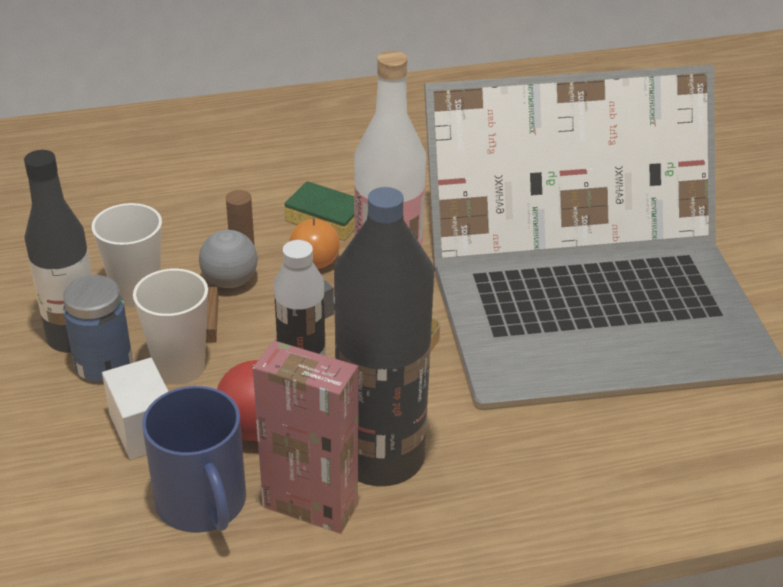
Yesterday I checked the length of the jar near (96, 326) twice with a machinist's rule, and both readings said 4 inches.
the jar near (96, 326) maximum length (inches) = 4
